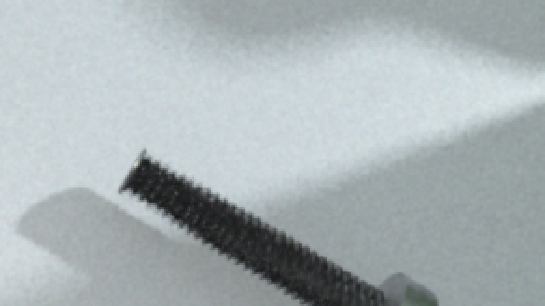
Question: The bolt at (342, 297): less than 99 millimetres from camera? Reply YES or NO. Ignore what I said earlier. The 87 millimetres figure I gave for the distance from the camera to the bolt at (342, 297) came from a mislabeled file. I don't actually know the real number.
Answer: NO

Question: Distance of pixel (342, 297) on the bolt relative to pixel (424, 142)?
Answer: approx. 40 millimetres

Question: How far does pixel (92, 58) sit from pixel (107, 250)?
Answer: approx. 32 millimetres

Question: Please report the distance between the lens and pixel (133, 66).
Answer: approx. 136 millimetres

